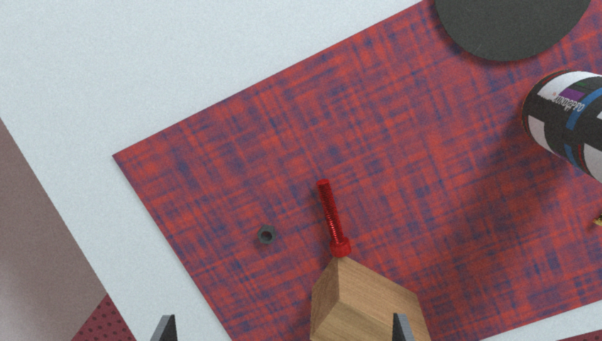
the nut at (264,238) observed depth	34 centimeters
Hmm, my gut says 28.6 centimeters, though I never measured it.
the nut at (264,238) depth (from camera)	34 centimeters
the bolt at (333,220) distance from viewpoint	32.3 centimeters
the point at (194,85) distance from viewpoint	30.9 centimeters
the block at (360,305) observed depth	29.5 centimeters
